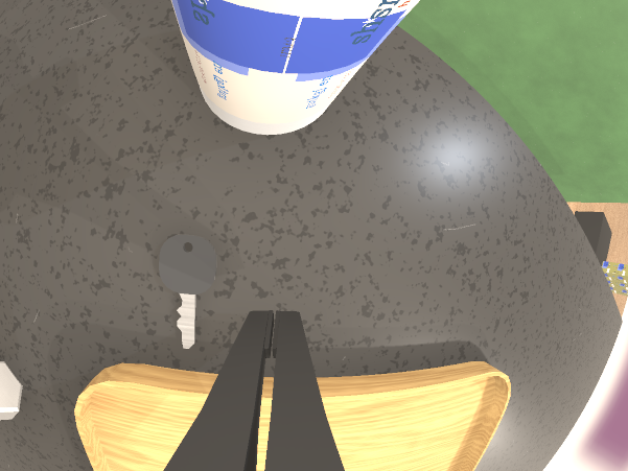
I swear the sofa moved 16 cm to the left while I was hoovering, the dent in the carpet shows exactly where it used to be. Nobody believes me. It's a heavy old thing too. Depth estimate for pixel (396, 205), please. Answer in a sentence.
The range from the camera to pixel (396, 205) is 12.5 cm.

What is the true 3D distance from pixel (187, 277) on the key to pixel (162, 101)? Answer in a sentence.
A string stretched from pixel (187, 277) on the key to pixel (162, 101) would measure 7.4 cm.

